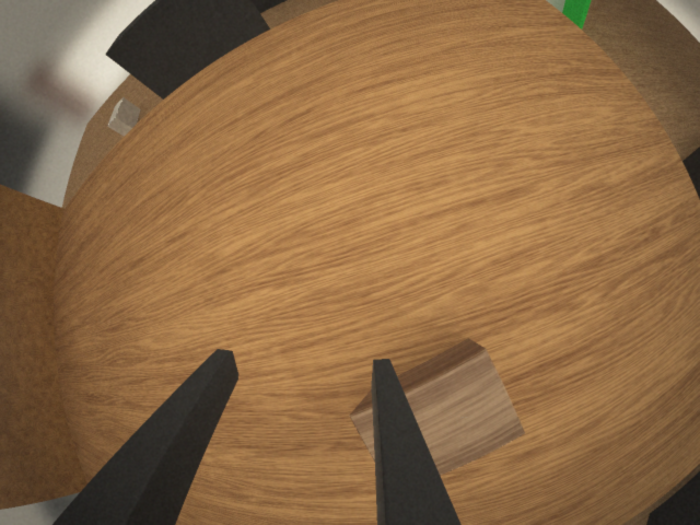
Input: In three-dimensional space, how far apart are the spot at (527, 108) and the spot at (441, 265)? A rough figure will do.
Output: around 18 centimetres
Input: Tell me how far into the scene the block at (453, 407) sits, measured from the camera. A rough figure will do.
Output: around 12 centimetres
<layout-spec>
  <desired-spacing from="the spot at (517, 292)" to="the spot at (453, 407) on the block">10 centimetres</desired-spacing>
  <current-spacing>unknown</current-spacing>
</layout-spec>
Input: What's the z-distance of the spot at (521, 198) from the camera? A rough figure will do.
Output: around 19 centimetres
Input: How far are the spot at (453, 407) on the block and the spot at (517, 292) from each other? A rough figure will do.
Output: around 11 centimetres
